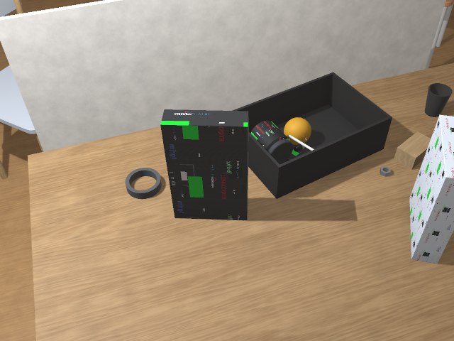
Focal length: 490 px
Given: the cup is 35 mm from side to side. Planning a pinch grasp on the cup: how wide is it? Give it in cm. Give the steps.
Real span ≈ 3.5 cm (your figure)
So the width is 3.5 cm.
